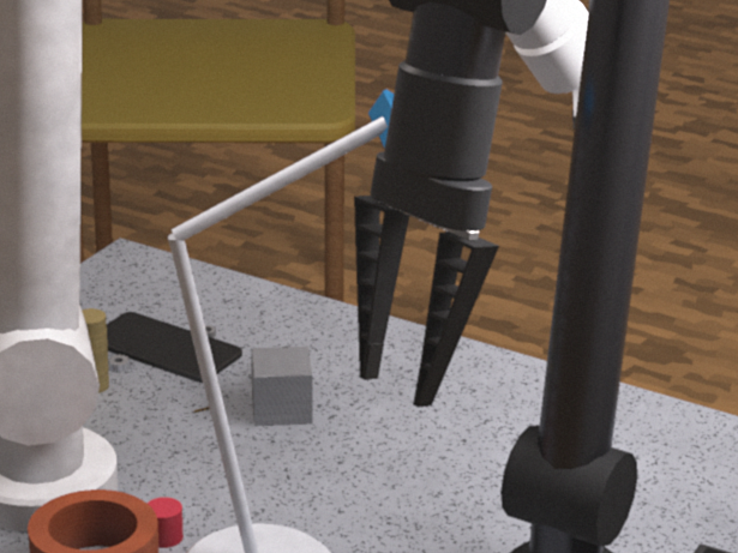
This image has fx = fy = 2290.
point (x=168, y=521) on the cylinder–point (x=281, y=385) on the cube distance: 0.22 m
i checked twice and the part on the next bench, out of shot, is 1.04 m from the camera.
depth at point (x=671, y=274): 3.83 m
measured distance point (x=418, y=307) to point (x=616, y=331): 1.92 m
